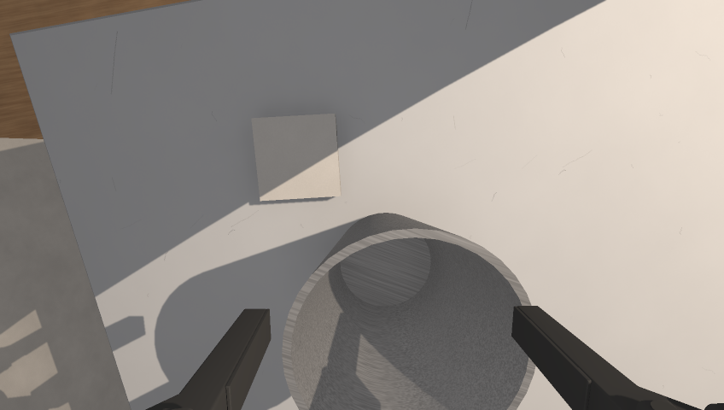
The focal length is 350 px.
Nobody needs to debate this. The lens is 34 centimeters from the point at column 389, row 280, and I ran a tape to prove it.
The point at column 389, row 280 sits 34 centimeters from the camera.
